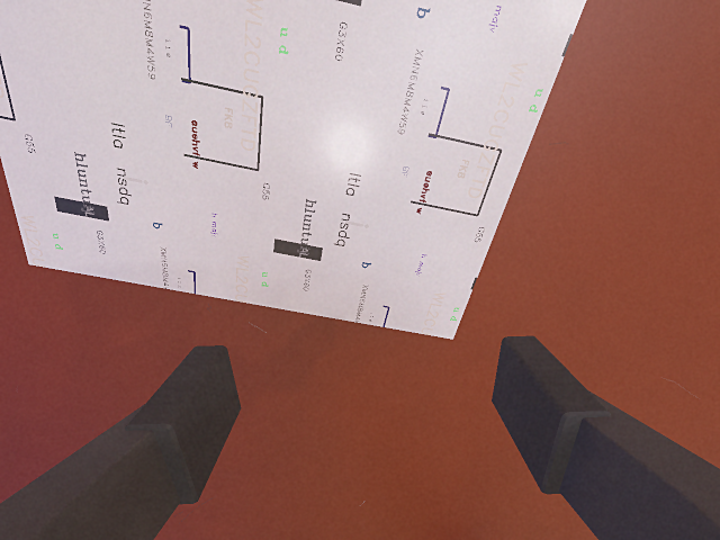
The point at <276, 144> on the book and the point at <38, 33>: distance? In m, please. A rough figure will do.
0.1 meters

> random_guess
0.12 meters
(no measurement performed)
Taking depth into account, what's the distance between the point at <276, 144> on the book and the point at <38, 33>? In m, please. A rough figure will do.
0.1 meters

